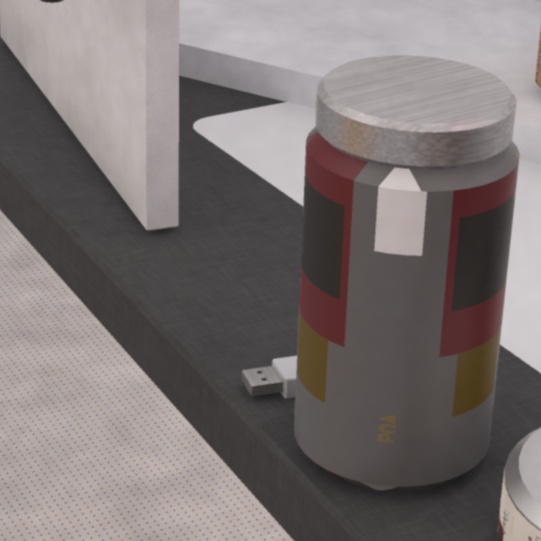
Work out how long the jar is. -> 14.1cm
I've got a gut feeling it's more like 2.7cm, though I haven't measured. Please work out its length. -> 14.1cm
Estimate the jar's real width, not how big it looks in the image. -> 6.6cm
